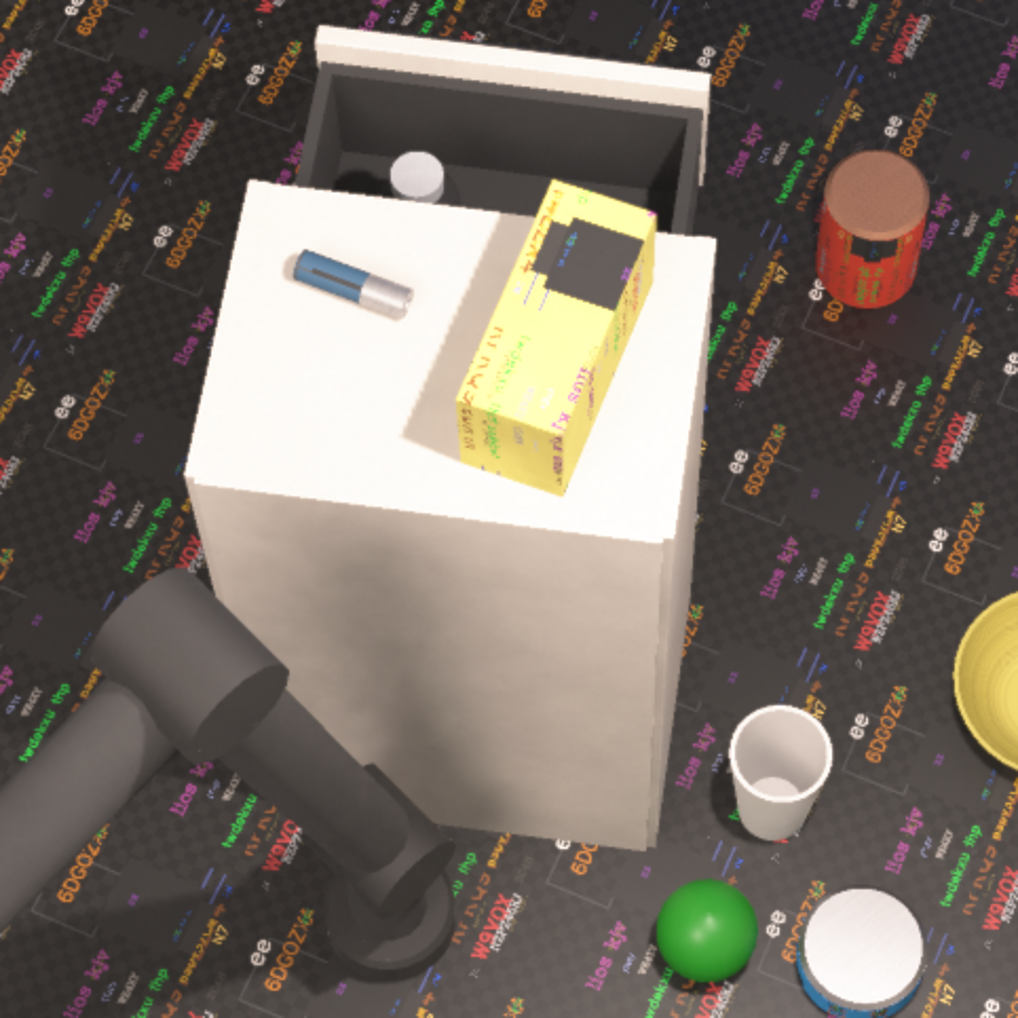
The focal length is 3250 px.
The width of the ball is 0.2 feet.
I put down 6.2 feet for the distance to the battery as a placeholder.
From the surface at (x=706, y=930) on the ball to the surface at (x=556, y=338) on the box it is 1.8 feet.
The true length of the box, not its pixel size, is 0.5 feet.
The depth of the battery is 5.8 feet.
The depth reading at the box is 5.6 feet.
